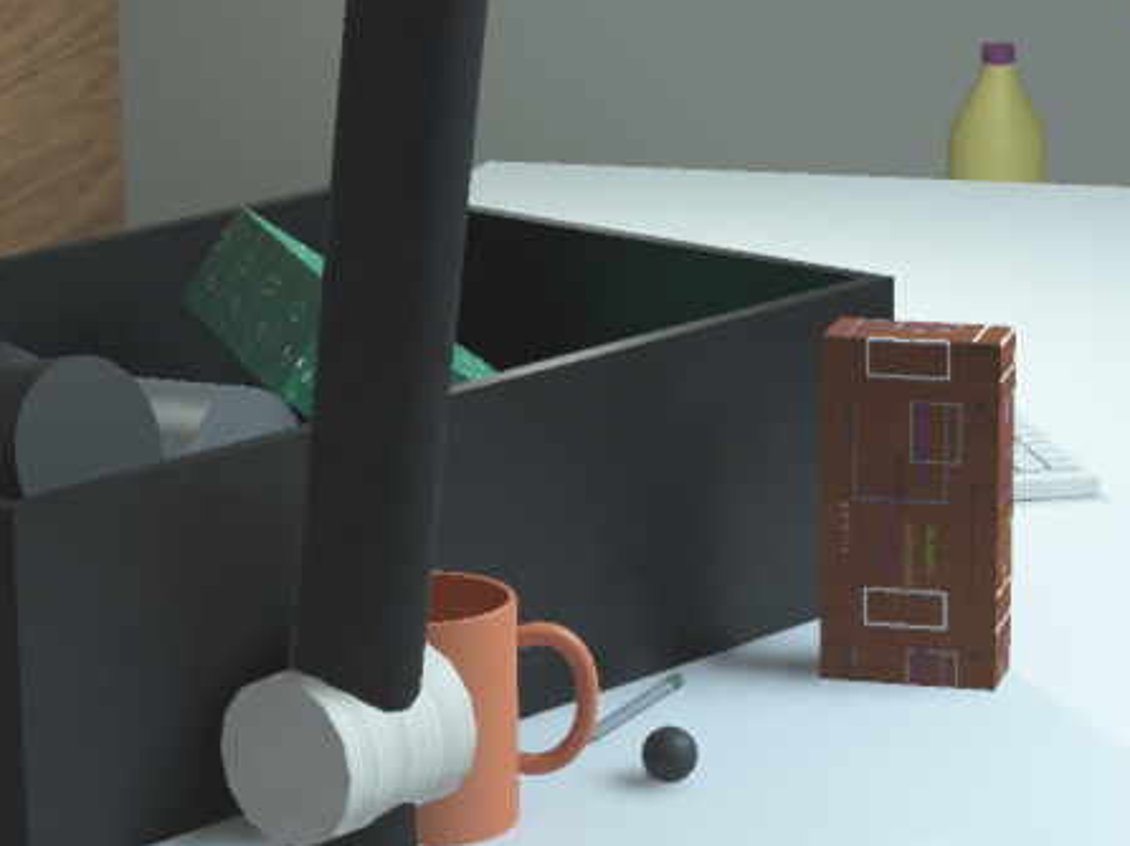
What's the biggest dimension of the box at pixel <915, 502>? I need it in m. It comes to about 0.18 meters.
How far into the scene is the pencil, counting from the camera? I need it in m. 2.24 meters, roughly.
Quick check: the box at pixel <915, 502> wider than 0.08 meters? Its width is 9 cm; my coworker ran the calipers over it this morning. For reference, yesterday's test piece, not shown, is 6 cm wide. yes
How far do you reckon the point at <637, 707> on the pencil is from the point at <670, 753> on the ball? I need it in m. Straight line: 0.11 meters.
